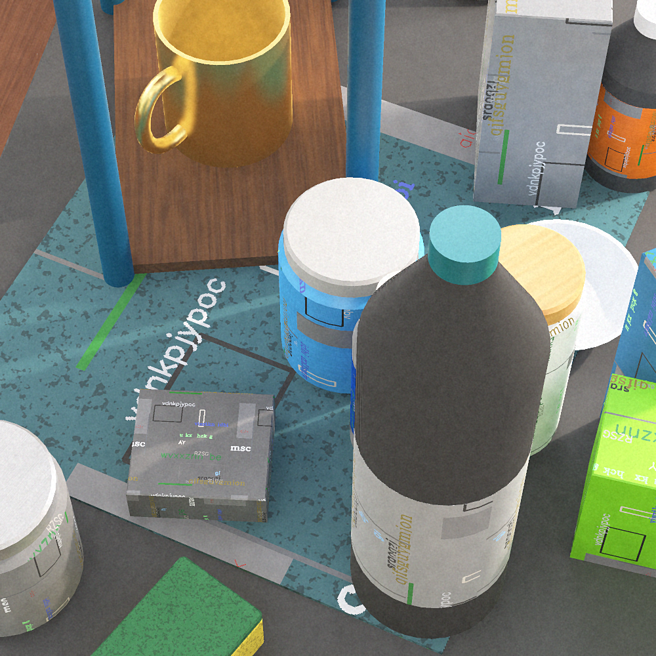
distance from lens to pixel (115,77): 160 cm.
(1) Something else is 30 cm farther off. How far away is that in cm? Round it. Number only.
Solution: 190
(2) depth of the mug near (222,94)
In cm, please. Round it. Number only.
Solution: 146
